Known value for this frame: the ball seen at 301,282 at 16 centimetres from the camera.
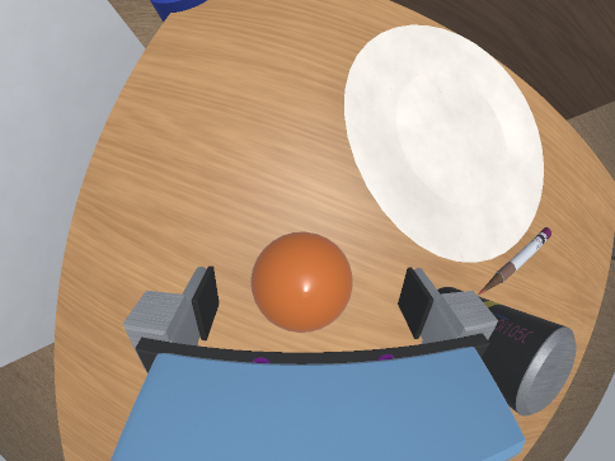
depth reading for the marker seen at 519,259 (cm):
24
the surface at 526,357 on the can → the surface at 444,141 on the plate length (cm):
21
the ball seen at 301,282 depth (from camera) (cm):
16
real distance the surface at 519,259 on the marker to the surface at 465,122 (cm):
16
